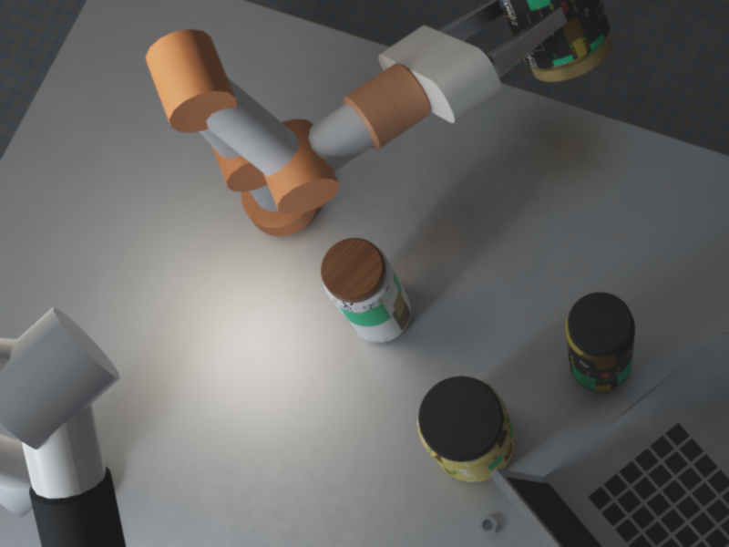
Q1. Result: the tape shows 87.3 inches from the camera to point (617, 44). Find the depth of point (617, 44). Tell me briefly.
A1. 87.3 inches, going by the figure you gave.

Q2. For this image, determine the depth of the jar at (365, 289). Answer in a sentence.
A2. The camera is 43.8 inches from the jar at (365, 289).

